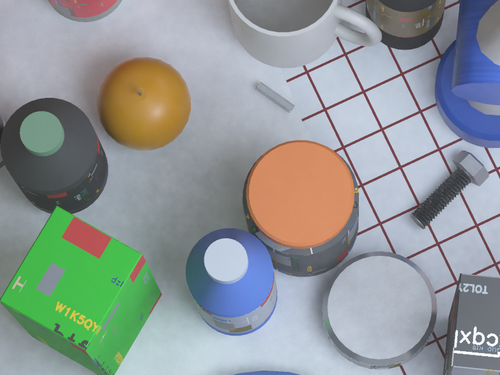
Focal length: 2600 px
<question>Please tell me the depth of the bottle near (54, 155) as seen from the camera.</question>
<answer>1.85 m.</answer>
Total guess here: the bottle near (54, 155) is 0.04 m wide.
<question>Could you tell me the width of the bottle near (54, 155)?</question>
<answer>0.07 m.</answer>
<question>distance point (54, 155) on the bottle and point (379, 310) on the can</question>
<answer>0.27 m.</answer>
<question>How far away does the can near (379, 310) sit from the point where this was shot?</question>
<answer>1.92 m.</answer>
